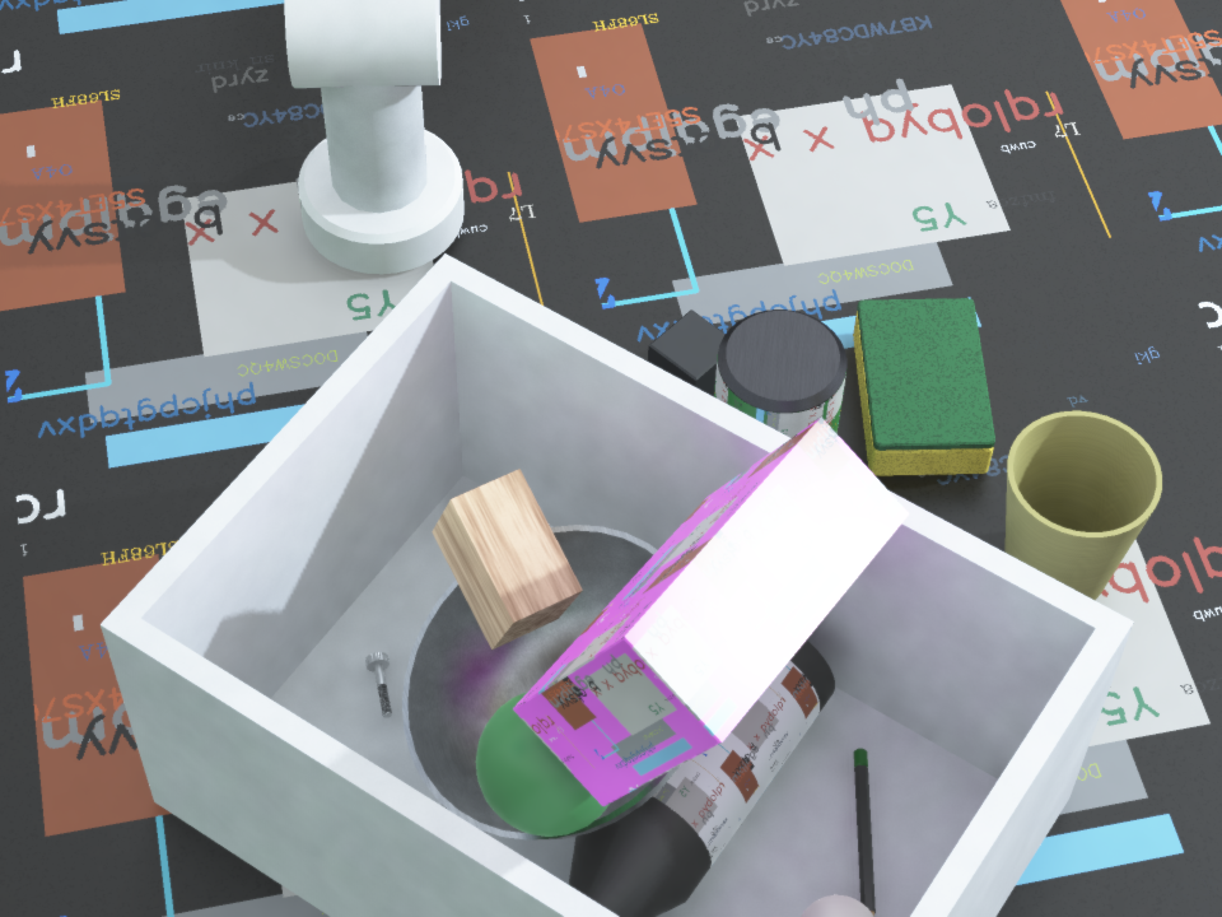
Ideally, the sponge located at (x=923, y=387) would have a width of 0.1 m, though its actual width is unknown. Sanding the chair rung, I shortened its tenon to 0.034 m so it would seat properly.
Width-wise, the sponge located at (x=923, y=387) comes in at 0.07 m.
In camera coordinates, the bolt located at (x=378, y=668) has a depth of 1.24 m.
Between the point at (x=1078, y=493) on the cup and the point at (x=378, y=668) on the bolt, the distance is 0.38 m.
